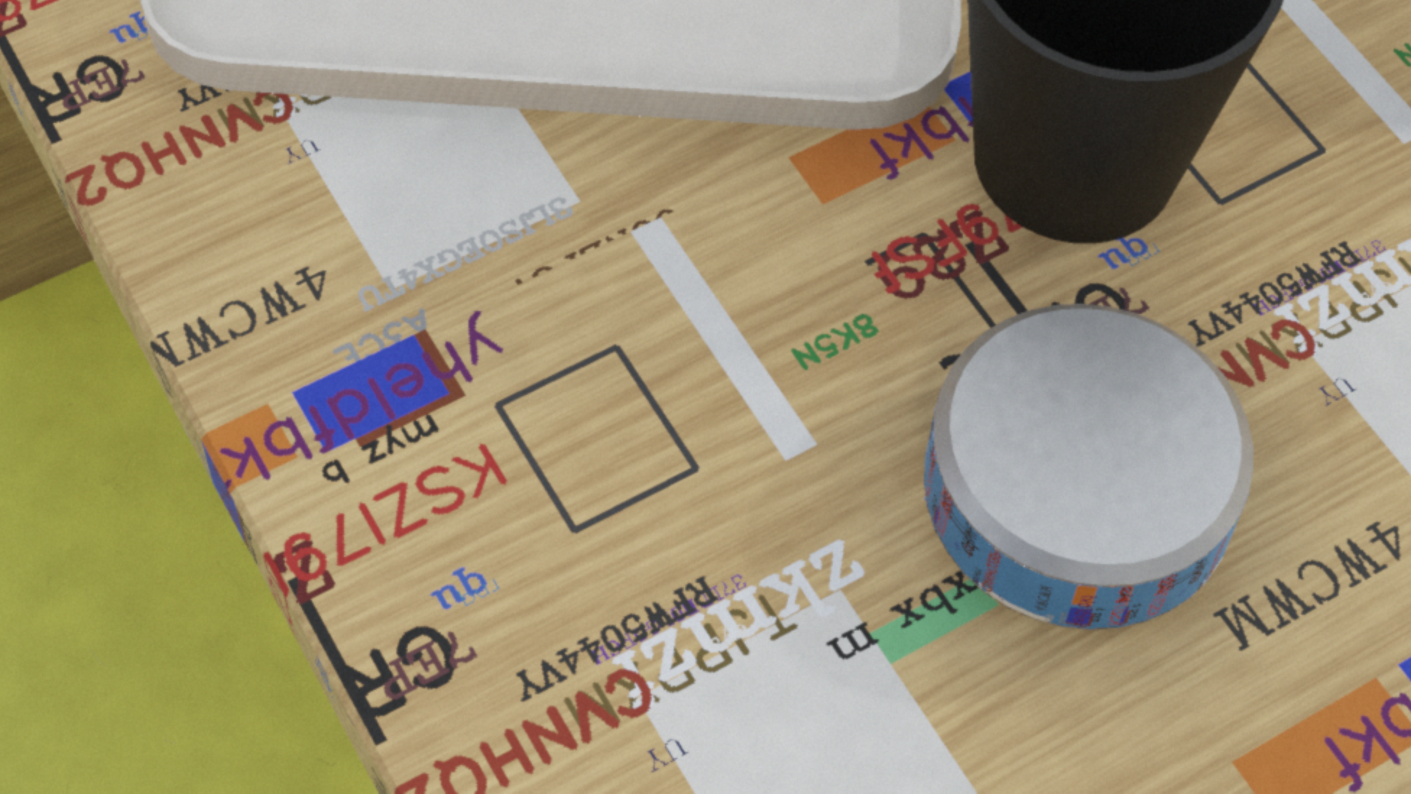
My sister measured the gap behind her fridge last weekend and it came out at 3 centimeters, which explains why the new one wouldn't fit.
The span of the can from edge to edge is 8.3 centimeters.
